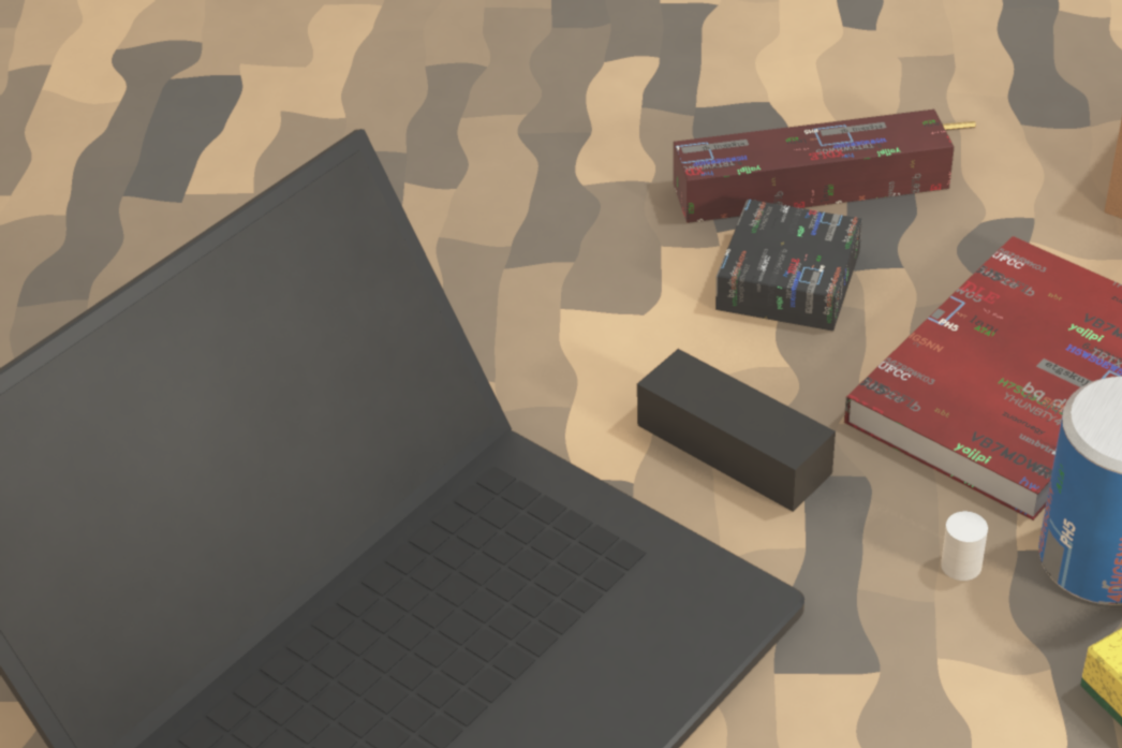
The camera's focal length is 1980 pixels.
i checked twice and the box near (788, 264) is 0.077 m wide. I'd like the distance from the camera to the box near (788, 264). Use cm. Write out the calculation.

Real size ~ 7.7 cm (your figure)
Opposite edges: (726, 253), (850, 275)
Size in pixels = sqrt((850 - 726)**2 + (275 - 253)**2) = 126 px
Distance = focal length * real size / size in pixels = 1980 * 7.7 / 126 = 121.0 cm
